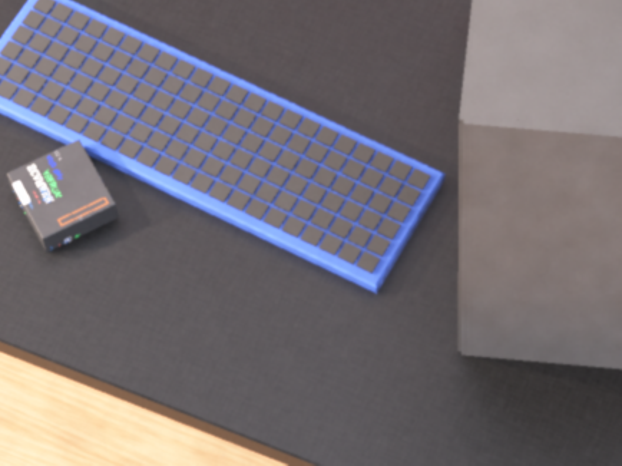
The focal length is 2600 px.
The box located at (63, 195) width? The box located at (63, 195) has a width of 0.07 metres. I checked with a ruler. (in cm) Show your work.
Actual span = 7.0 cm (given)
So the width is 7.0 cm.
